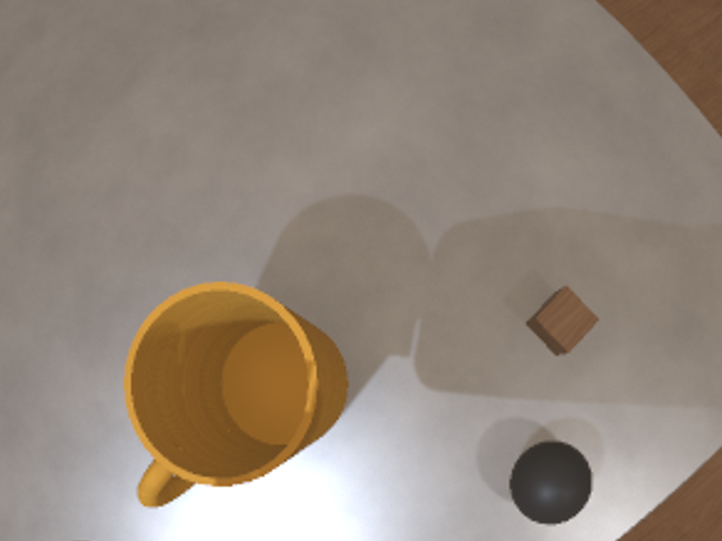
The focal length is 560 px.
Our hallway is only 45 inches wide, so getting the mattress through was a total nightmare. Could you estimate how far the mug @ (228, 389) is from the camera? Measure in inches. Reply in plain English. Seen from the camera, the mug @ (228, 389) lies at a depth of 11.6 inches.
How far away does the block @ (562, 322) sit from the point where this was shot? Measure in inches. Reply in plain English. The camera is separated from the block @ (562, 322) by 10.6 inches.
